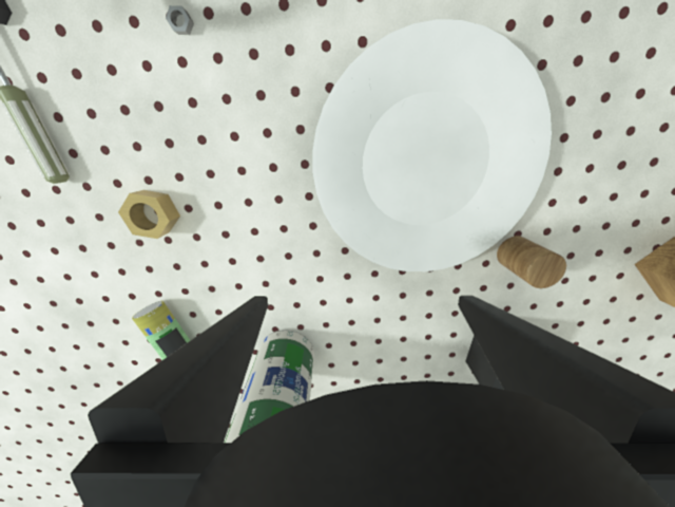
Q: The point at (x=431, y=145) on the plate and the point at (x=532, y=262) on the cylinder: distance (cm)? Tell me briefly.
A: ~11.1 centimetres
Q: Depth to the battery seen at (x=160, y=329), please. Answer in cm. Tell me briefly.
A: 23.7 centimetres.
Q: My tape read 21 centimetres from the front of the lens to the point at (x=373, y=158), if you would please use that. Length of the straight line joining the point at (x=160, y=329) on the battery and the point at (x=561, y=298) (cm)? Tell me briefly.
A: 36.2 centimetres
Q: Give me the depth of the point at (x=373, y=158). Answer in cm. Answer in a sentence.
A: I'll go with the given 21 centimetres.
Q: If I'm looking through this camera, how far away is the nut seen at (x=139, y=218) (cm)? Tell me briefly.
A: 22 centimetres from the camera.
